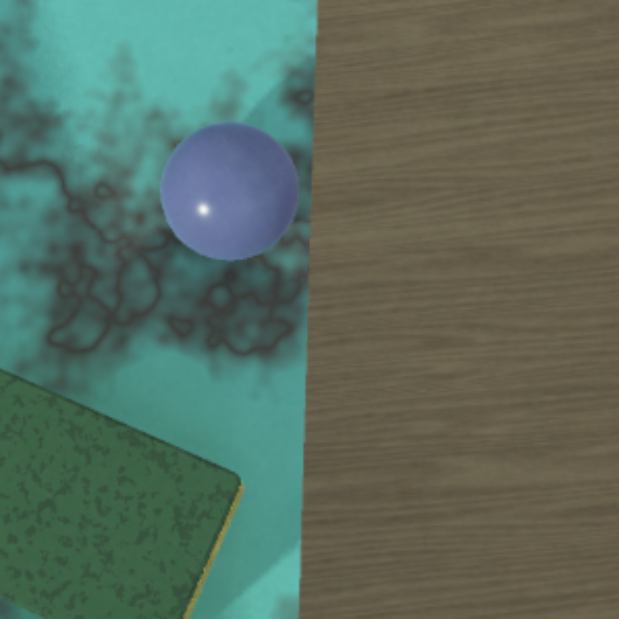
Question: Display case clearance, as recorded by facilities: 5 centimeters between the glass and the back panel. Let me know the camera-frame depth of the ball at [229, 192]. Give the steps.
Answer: True size ≈ 4.1 cm
Edges: (160, 191), (298, 191)
Size in pixels = 298 - 160 = 138 px
Focal length ≈ 1210 px
Depth = focal length · true size / size in pixels = 1210 · 4.1 / 138 = 35.9 cm
